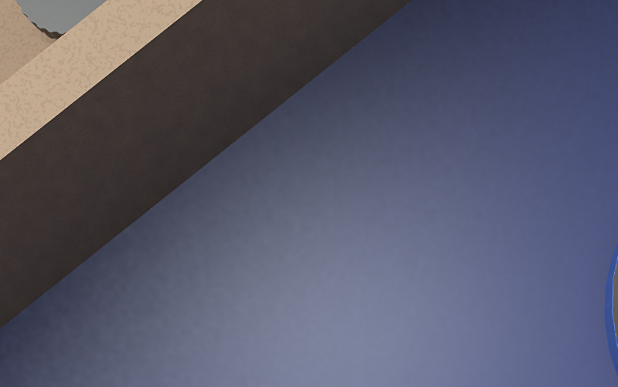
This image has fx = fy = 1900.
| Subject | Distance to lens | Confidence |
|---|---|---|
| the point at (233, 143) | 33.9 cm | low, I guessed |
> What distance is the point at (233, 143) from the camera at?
46.5 cm
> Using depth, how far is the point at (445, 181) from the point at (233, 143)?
5.3 cm
